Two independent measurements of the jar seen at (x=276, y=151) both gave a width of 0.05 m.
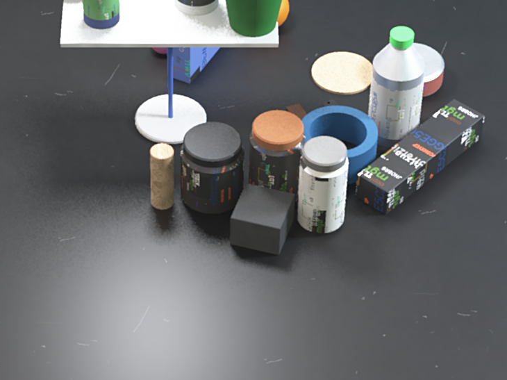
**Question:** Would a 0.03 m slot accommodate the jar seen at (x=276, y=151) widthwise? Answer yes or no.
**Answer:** no

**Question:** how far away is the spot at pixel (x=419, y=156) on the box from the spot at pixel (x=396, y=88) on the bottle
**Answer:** 0.07 m

